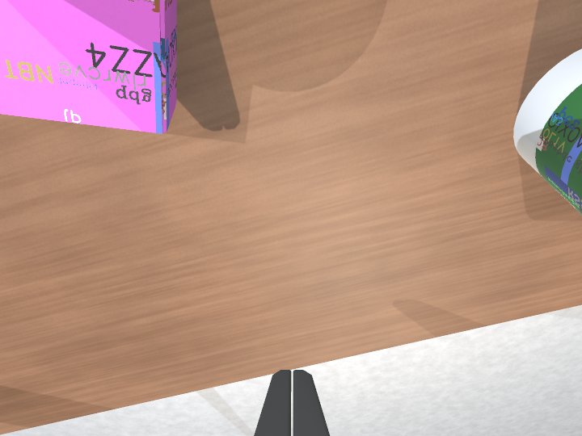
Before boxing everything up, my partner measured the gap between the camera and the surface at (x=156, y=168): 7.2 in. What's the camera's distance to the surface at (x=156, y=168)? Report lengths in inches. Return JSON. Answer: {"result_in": 7.2}
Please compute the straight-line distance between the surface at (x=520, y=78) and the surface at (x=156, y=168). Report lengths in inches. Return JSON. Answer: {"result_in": 6.7}
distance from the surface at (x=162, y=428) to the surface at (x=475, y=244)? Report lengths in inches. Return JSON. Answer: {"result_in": 128.5}
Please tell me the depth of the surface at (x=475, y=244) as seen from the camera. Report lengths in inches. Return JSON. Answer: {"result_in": 9.3}
